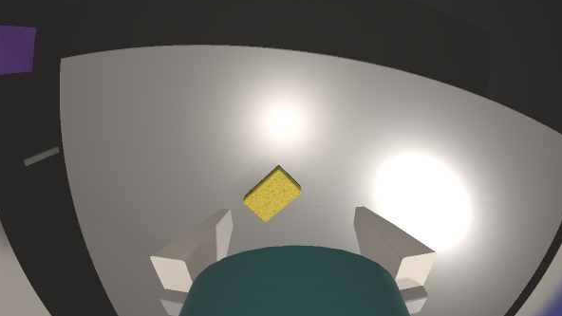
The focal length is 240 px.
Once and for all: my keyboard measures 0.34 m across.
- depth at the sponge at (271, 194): 0.398 m.
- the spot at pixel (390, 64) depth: 1.167 m.
